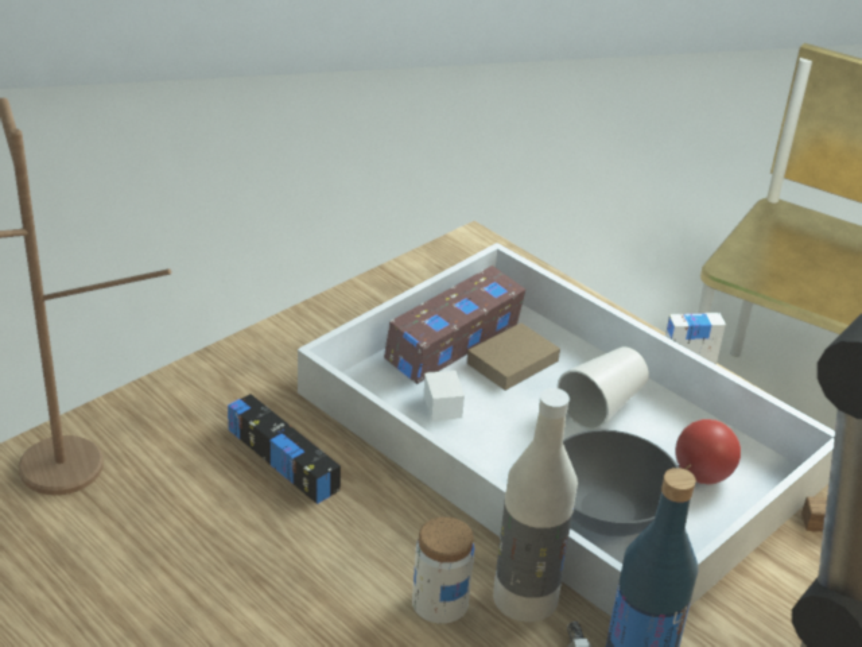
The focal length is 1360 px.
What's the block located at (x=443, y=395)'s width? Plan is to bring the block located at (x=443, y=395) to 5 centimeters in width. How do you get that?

Distance from the camera ~ 181.6 cm
Endpoints: (425, 397), (464, 394)
Size in pixels = sqrt((464 - 425)**2 + (397 - 394)**2) = 39 px
Actual size = distance from the camera * size in pixels / focal length = 181.6 * 39 / 1360 = 5.2 cm
